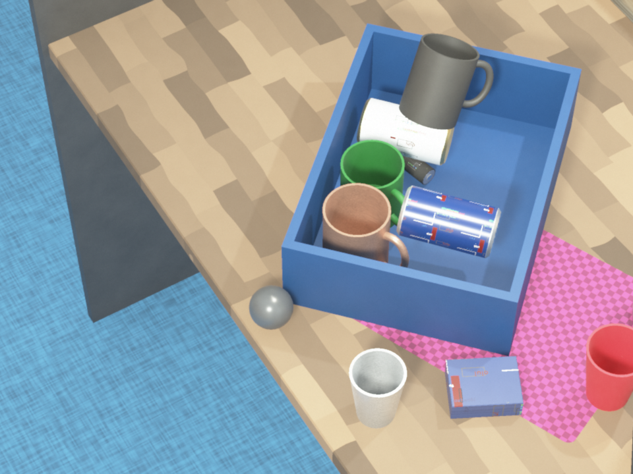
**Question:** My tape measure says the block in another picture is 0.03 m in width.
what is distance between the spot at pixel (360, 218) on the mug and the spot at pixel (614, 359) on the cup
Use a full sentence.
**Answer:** The vector from the spot at pixel (360, 218) on the mug to the spot at pixel (614, 359) on the cup has a length of 0.38 m.

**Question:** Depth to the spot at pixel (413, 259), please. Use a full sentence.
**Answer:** The distance from the camera to the spot at pixel (413, 259) is 2.26 m.

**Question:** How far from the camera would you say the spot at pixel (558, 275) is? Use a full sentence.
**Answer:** The distance from the camera to the spot at pixel (558, 275) is 2.25 m.

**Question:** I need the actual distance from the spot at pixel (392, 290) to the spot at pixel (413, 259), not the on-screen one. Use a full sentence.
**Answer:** The segment joining the spot at pixel (392, 290) and the spot at pixel (413, 259) has a length of 0.14 m.

